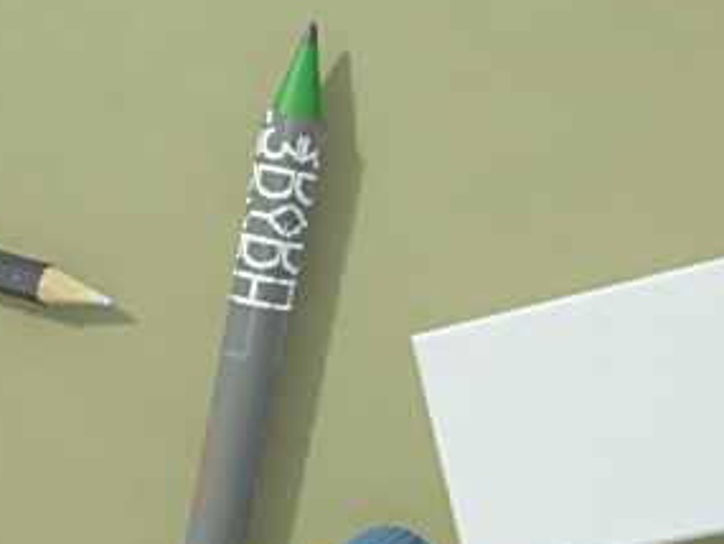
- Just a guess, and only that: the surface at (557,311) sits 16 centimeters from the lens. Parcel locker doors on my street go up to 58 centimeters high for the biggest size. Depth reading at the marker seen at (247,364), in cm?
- 25.6 centimeters
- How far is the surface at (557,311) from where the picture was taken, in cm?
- 21.3 centimeters
